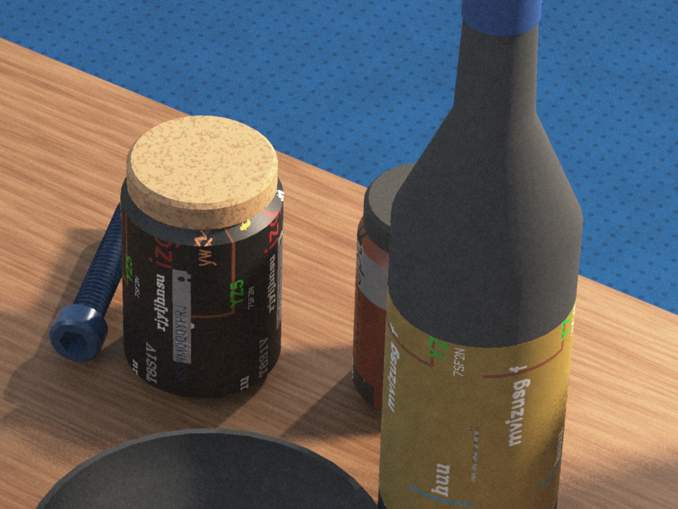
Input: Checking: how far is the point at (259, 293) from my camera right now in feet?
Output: 4.8 feet.
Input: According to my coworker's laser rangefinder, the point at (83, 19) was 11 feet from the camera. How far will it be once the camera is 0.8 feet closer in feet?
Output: 10.2 feet.
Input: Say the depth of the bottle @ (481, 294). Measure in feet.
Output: 4.3 feet.
